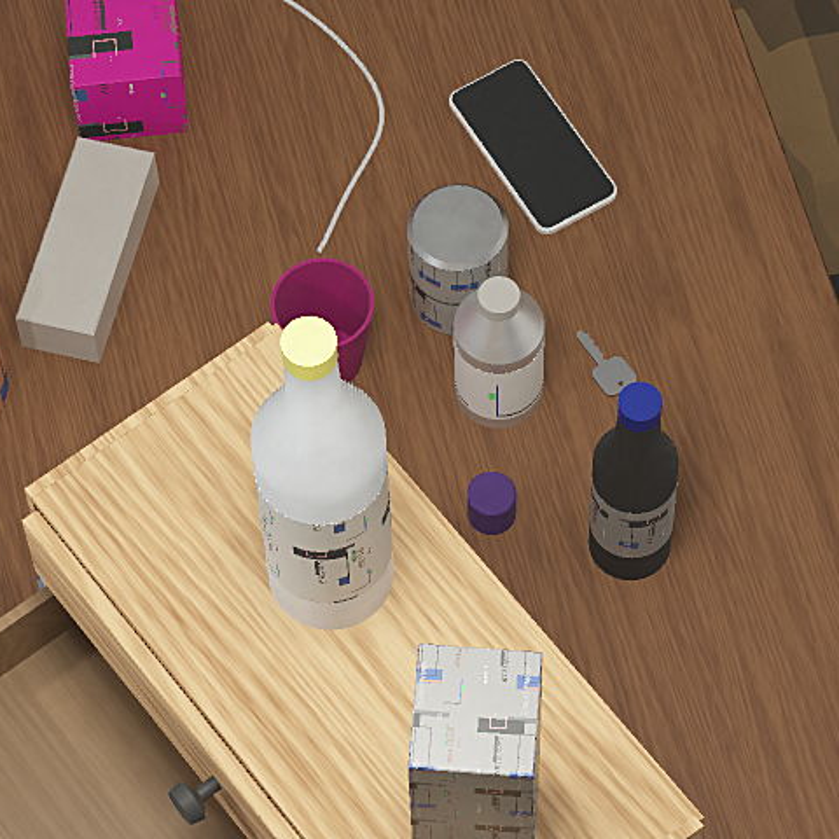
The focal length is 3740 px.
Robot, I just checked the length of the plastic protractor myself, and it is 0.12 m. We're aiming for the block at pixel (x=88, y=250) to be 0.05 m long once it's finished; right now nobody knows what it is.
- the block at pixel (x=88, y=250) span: 0.17 m
